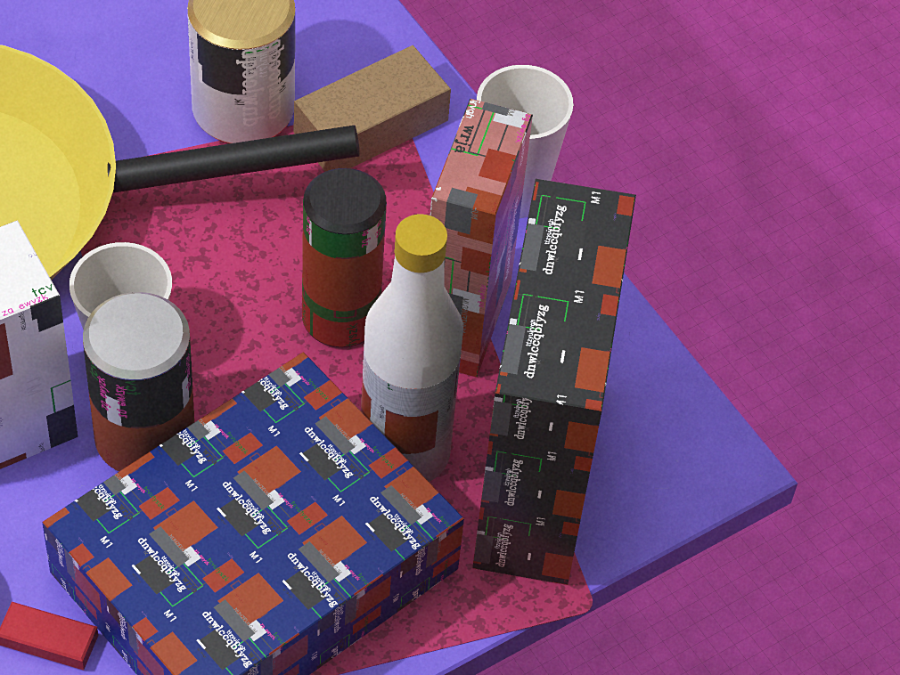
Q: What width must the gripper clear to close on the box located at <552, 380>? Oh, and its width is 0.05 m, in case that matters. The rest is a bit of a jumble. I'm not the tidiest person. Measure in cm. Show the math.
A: Real size ≈ 5.0 cm (your figure)
There's nothing to calculate: the width is 5.0 cm.
